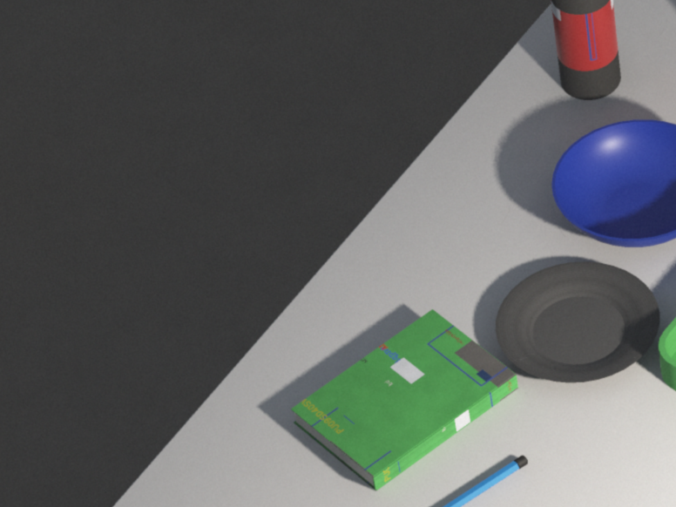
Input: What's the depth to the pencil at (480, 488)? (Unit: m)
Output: 3.72 meters
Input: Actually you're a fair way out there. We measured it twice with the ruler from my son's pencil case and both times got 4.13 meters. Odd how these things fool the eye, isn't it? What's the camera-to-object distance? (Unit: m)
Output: 4.13 meters
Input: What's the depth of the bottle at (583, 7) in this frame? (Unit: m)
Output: 4.41 meters
